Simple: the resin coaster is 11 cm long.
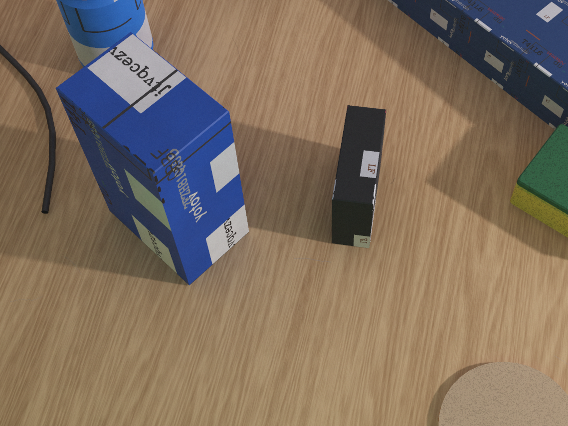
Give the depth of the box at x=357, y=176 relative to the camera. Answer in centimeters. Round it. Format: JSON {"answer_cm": 62}
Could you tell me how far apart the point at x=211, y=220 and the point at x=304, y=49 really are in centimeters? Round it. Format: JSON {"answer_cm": 22}
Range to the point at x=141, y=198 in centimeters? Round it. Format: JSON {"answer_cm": 58}
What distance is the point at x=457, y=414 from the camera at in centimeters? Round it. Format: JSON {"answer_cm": 60}
